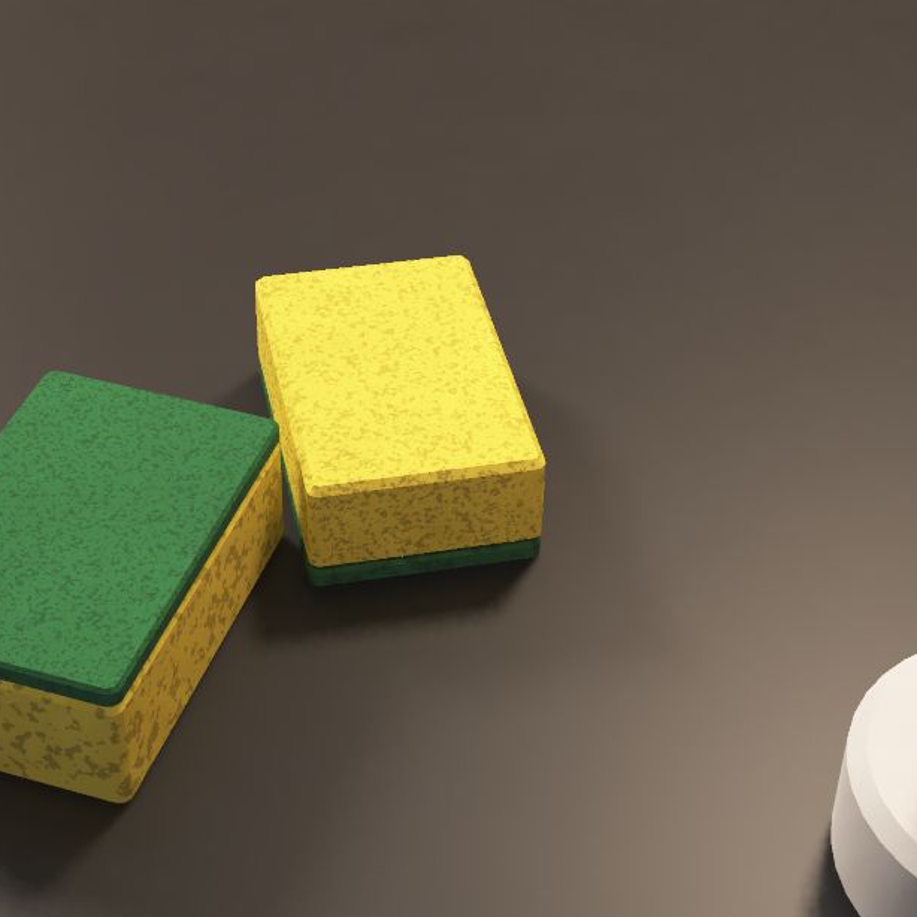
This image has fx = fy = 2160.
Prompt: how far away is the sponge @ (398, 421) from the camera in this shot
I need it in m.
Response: In camera coordinates, the sponge @ (398, 421) has a depth of 0.567 meters.

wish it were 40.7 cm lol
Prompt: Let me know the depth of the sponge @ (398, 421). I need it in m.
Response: The range from the camera to the sponge @ (398, 421) is 0.567 meters.

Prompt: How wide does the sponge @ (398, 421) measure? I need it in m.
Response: The span of the sponge @ (398, 421) from edge to edge is 0.065 meters.

